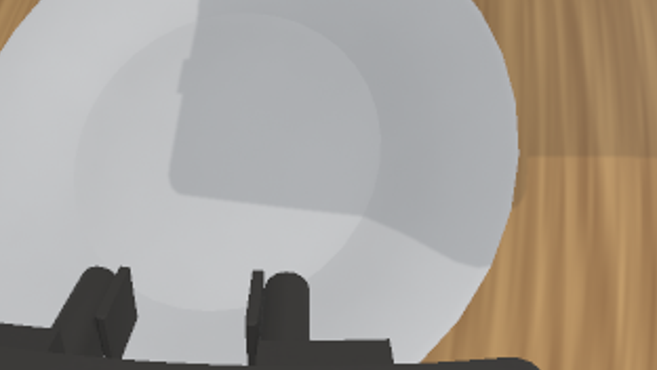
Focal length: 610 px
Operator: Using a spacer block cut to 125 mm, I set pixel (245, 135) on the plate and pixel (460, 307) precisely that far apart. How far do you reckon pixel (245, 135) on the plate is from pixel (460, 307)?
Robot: 125 mm
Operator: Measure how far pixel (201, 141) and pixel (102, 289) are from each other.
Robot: about 149 mm
